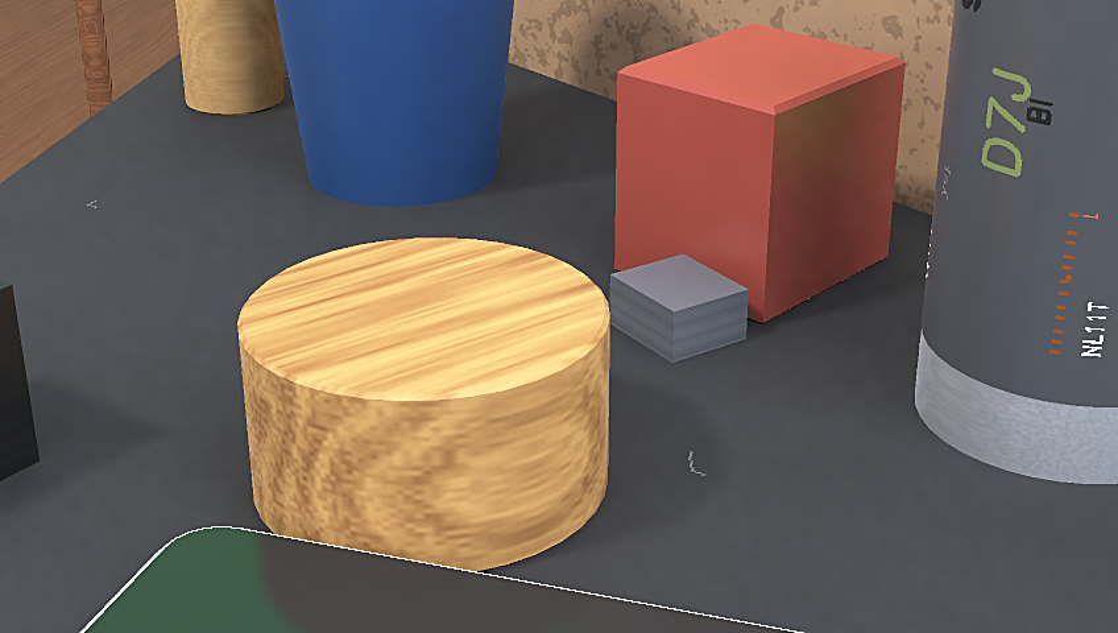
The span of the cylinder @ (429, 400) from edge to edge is 0.06m.
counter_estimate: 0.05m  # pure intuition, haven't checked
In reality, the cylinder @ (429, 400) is 0.06m wide.
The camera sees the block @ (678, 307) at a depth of 0.33m.
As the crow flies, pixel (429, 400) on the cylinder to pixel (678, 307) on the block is 0.09m.
